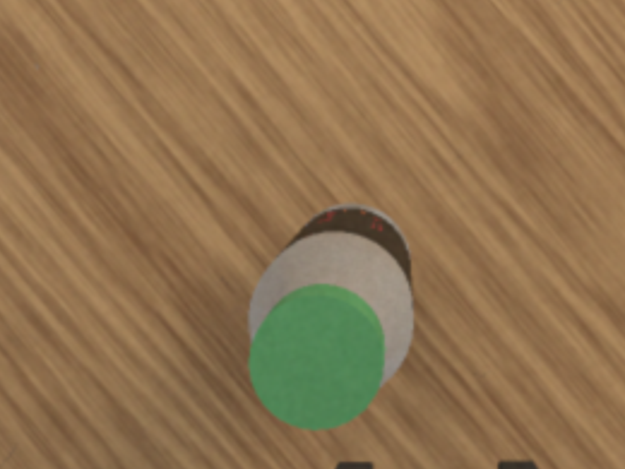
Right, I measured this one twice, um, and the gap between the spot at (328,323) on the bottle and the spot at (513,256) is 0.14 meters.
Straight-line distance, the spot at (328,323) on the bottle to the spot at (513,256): 0.14 meters.
